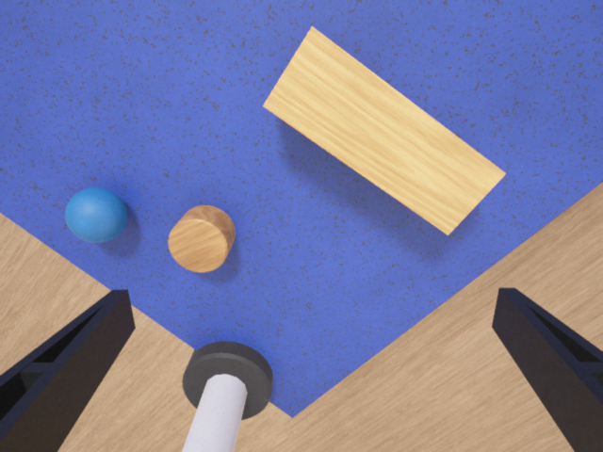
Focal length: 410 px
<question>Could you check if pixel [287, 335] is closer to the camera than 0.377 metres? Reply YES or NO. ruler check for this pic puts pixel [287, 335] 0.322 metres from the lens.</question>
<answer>YES</answer>
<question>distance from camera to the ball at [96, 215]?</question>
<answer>0.252 metres</answer>
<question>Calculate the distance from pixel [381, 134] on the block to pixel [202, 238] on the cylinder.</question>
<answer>0.13 metres</answer>
